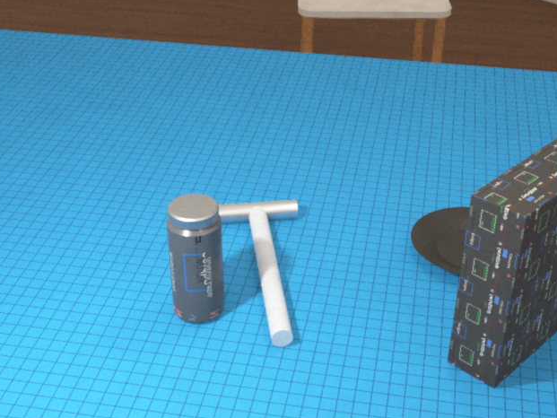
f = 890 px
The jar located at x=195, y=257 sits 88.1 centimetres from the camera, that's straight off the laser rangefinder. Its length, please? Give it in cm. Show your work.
Depth = 88.1 cm (from the question)
Edge pixels: (192, 193), (199, 322)
Span in the image = √((199 - 192)² + (322 - 193)²) = 129 px
Real span = depth × span in the image / focal length = 88.1 × 129 / 890 = 12.8 cm
